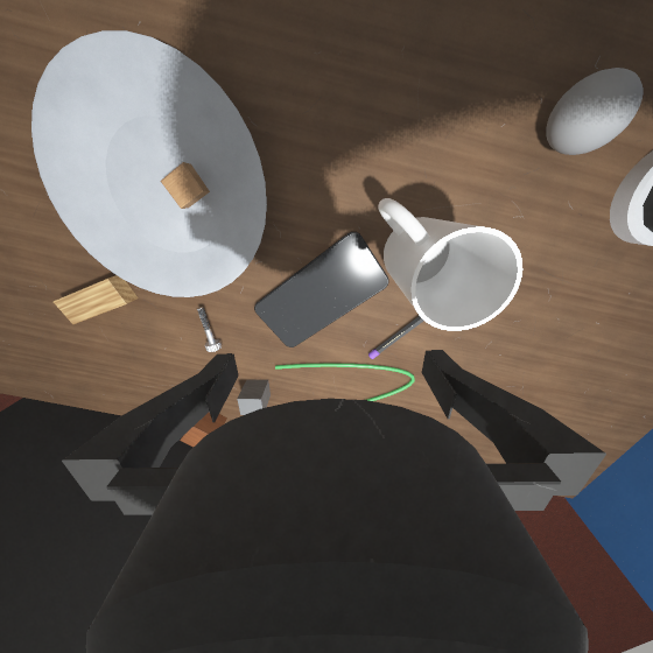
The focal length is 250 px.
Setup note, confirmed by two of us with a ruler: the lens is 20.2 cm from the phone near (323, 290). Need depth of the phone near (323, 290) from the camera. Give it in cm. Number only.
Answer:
20.2
